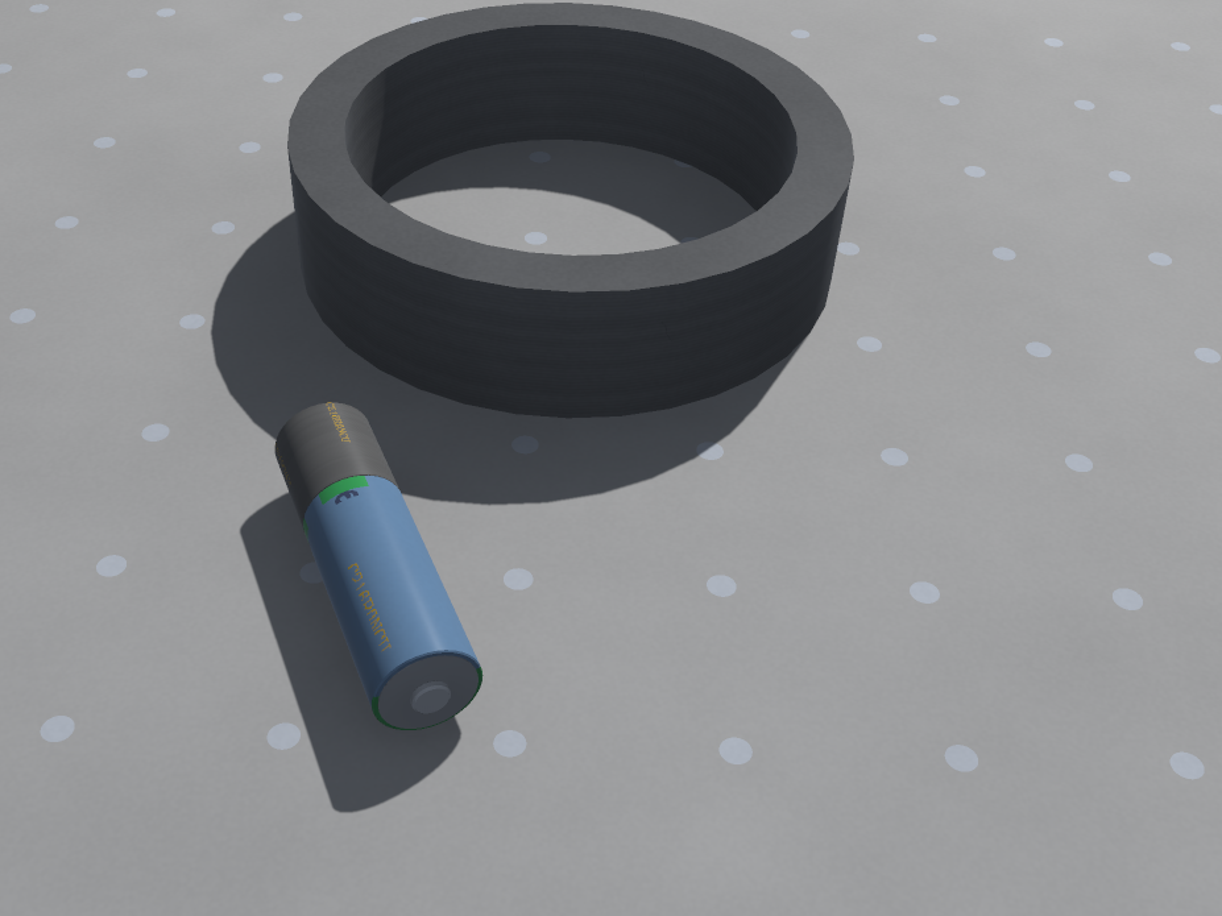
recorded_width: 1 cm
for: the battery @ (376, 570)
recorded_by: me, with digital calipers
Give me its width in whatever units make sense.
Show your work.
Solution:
True span ≈ 1.0 cm (from the question)
There's nothing to calculate: the width is 1.0 cm.
